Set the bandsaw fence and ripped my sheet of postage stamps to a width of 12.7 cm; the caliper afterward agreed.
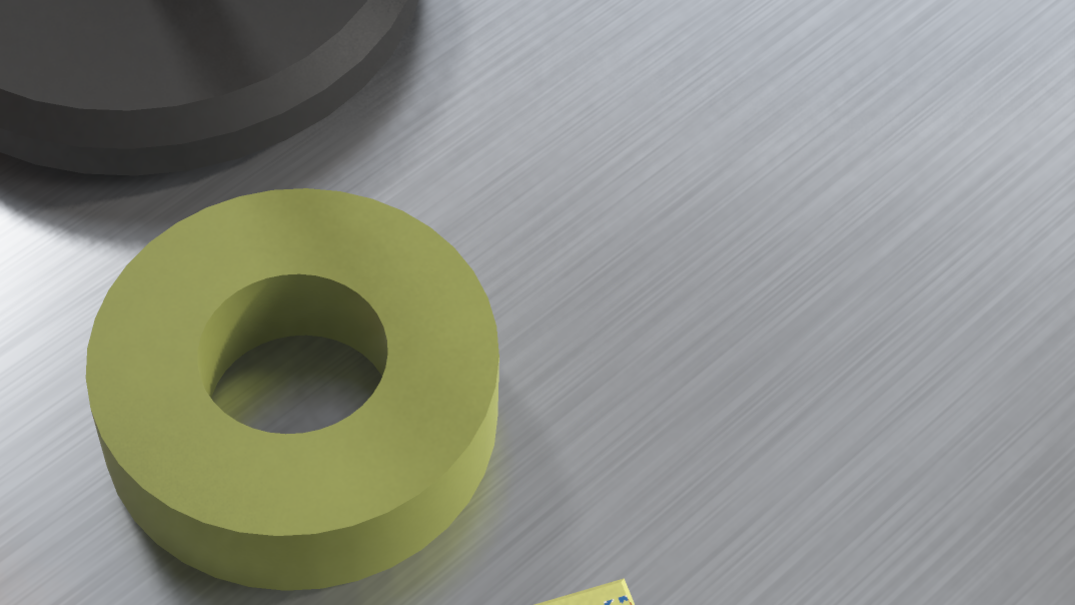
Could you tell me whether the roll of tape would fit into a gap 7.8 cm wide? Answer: Yes.
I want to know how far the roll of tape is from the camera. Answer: 33 cm.
